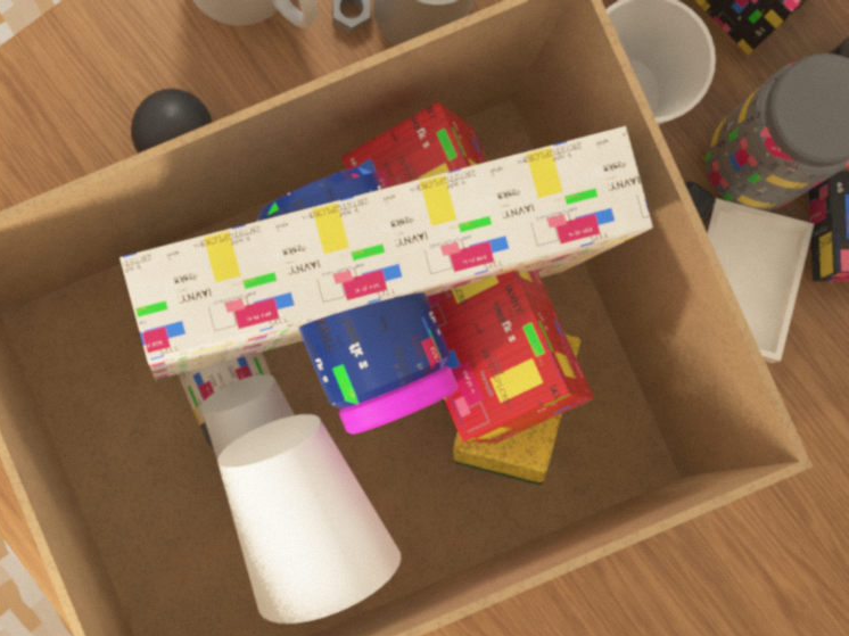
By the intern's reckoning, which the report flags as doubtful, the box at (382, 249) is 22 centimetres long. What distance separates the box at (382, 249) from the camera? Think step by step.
Actual size ≈ 27.9 cm
Opposite edges: (137, 318), (641, 185)
Size in pixels = sqrt((641 - 137)^2 + (318 - 185)^2) = 521 px
Focal length ≈ 1400 px
Distance from the camera = focal length * actual size / size in pixels = 1400 * 27.9 / 521 = 75.0 cm
